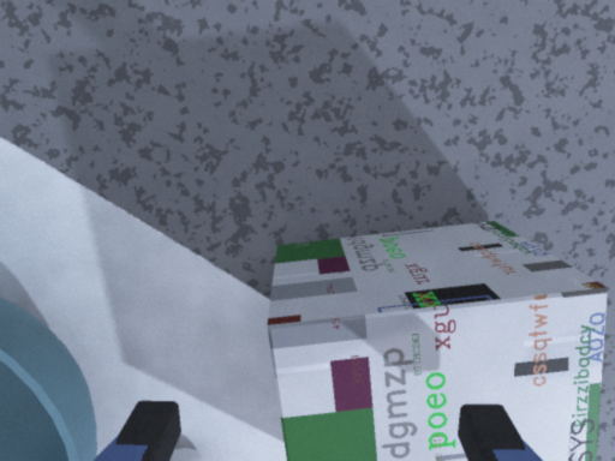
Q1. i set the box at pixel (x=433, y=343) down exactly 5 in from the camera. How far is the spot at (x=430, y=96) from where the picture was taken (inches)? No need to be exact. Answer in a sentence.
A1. The camera is 7 in from the spot at (x=430, y=96).

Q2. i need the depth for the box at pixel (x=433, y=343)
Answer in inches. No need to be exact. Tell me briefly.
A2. Based on your figure, 5 in.

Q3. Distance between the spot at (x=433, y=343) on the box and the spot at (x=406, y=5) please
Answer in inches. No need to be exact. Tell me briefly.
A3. 5 in

